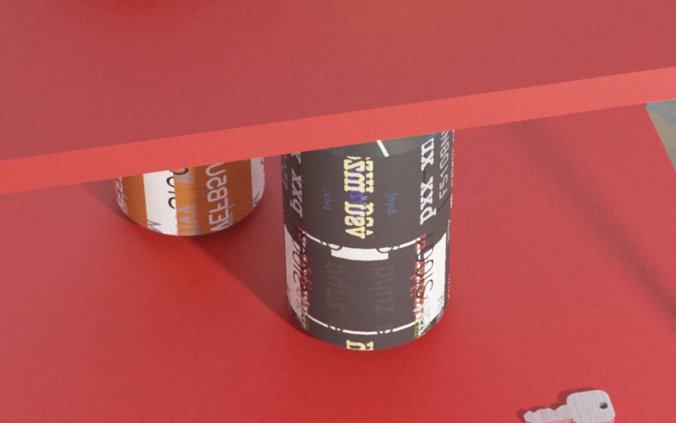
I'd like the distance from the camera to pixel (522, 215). About 1054 mm.
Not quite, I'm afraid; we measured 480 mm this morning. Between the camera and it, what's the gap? 480 mm.
